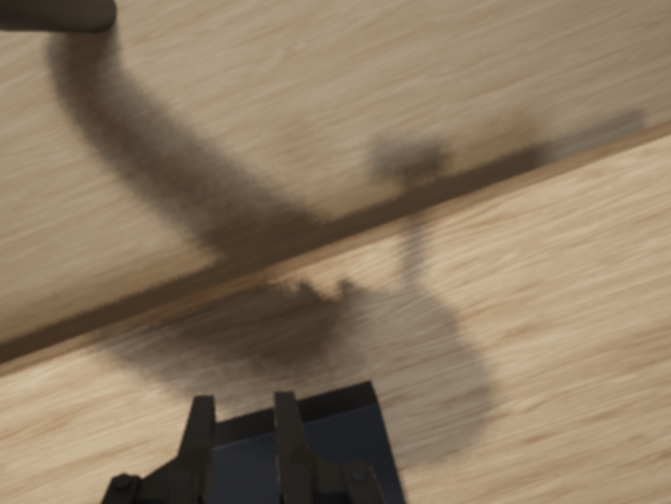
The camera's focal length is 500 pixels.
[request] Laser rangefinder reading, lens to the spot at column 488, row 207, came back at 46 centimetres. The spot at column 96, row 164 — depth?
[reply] 124 centimetres
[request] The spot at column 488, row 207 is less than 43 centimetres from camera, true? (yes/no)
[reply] no
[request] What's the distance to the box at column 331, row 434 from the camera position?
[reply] 49 centimetres
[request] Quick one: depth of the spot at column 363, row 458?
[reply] 51 centimetres
